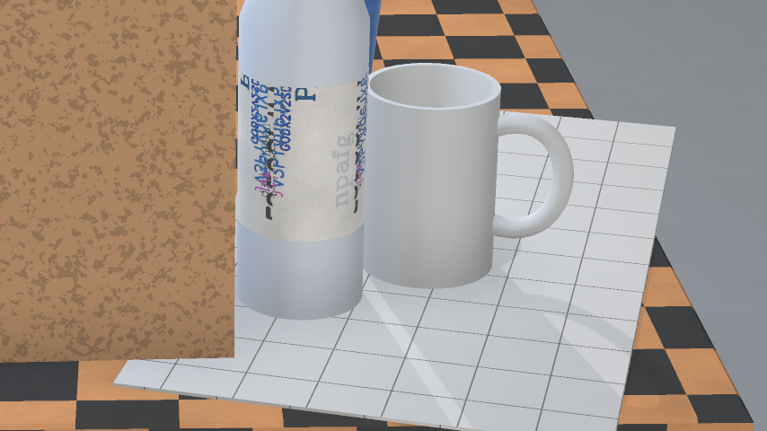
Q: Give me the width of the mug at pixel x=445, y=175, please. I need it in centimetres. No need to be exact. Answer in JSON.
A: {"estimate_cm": 10}
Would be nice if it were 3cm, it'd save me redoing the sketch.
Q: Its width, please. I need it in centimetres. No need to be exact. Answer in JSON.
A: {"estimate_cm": 10}
